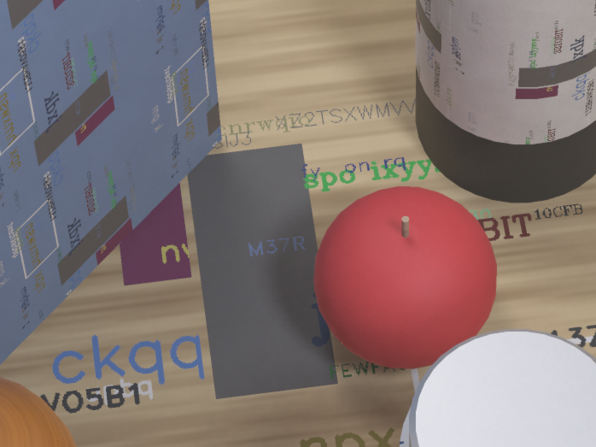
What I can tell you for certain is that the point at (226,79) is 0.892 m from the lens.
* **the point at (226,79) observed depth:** 0.892 m
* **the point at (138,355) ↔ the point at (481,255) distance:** 0.099 m
